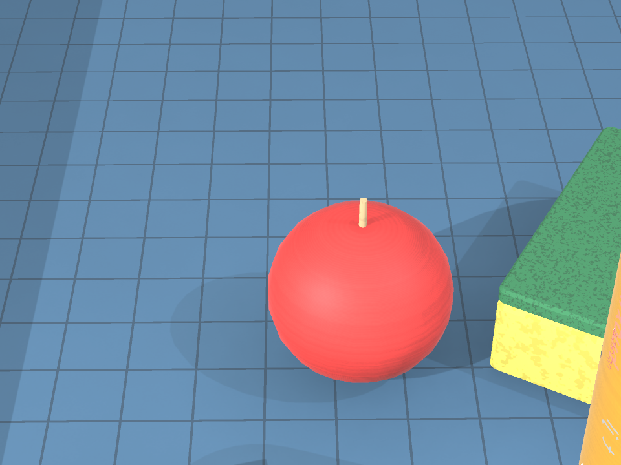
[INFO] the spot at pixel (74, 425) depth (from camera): 43 cm
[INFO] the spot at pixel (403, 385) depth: 45 cm
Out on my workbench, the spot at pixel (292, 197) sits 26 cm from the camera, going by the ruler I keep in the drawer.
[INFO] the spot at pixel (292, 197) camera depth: 26 cm
